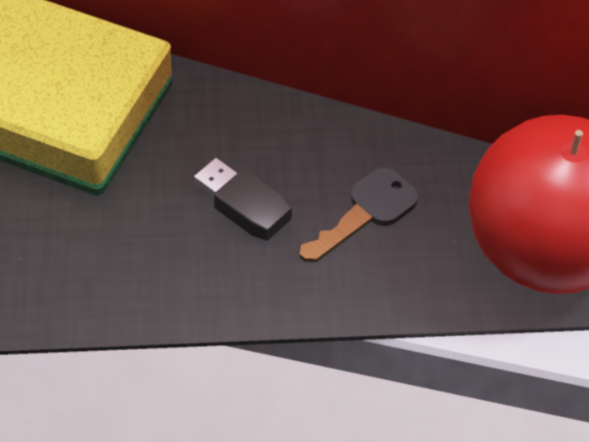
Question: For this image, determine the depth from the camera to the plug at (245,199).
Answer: 569 millimetres

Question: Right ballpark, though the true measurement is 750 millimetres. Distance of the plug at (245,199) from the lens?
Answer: 750 millimetres

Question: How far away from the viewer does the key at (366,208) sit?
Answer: 758 millimetres

